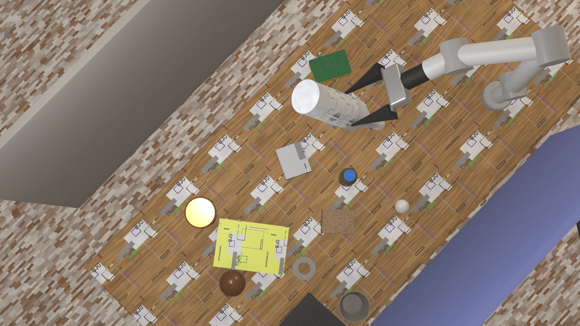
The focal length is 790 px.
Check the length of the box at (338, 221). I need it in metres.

Along its longest axis, the box at (338, 221) measures 0.09 meters.

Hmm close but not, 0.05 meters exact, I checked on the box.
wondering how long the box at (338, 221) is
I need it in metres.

The true length of the box at (338, 221), not its pixel size, is 0.05 meters.

